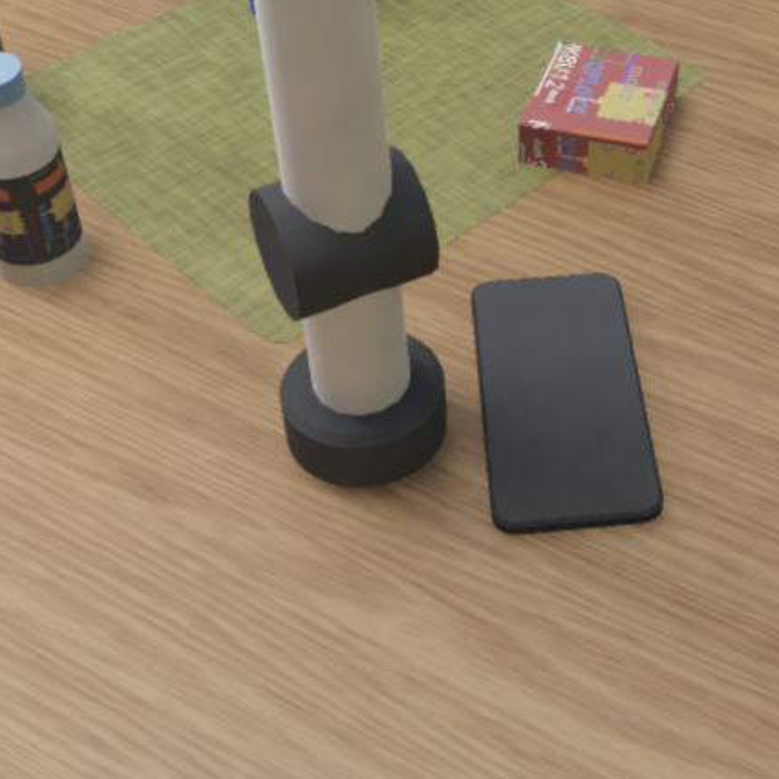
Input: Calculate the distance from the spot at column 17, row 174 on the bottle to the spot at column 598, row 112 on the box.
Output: Looks like 31 cm.
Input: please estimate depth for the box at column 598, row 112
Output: It's 87.1 cm away.
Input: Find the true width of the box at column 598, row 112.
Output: 7.8 cm
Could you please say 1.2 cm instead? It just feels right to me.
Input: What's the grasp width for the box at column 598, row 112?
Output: Around 7.8 cm, I'd say.
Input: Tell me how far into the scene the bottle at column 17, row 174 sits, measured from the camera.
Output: About 75.4 cm.
